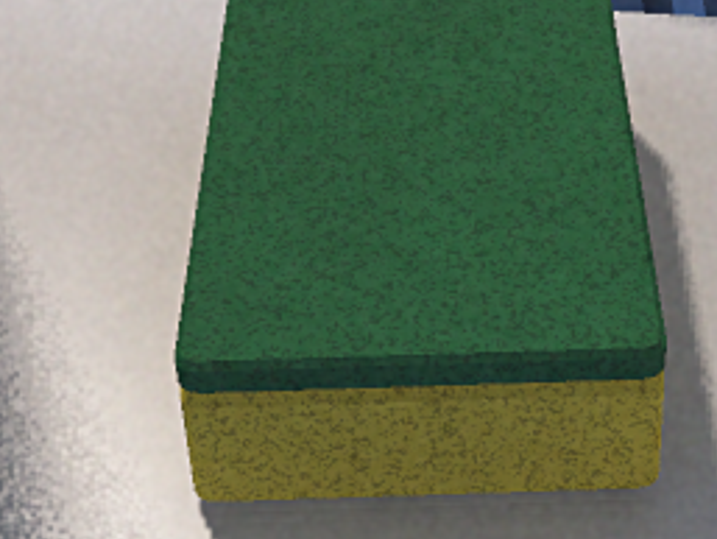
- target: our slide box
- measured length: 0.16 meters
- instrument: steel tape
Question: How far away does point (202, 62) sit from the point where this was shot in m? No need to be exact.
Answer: 0.37

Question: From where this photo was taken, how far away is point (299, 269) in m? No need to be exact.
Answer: 0.27

